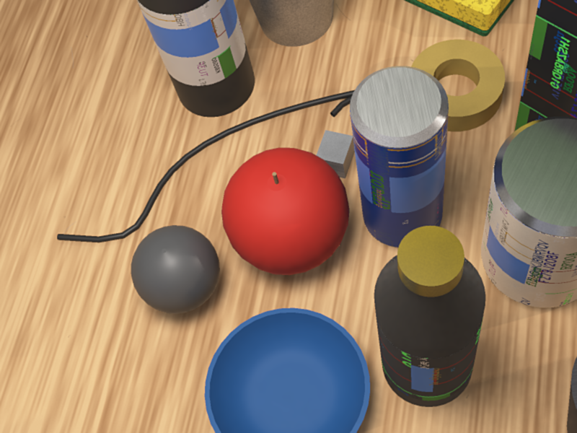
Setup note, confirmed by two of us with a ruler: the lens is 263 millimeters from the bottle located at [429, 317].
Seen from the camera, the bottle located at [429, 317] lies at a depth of 263 millimeters.
